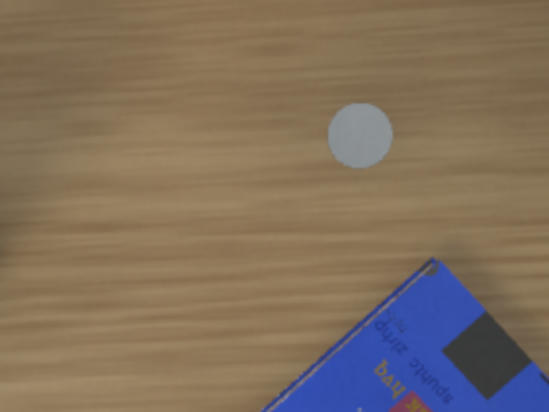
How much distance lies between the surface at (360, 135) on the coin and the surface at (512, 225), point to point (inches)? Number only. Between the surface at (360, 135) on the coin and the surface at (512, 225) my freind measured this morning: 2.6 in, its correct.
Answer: 2.6
